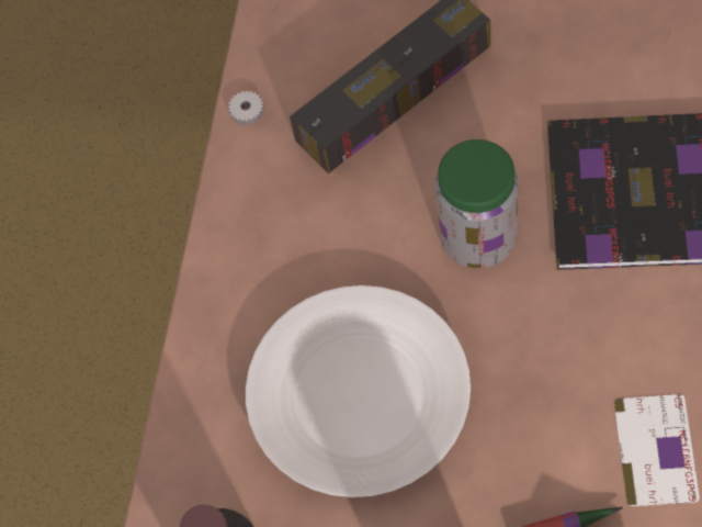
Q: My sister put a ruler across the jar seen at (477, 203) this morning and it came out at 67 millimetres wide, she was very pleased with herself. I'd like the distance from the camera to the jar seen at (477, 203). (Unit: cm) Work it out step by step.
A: True size = 6.7 cm (your figure)
Edges: (437, 203), (517, 203)
Size in the image = 517 − 437 = 80 px
Focal length ≈ 1530 px
Depth = focal length × true size ÷ size in the image = 1530 × 6.7 ÷ 80 = 128.1 cm
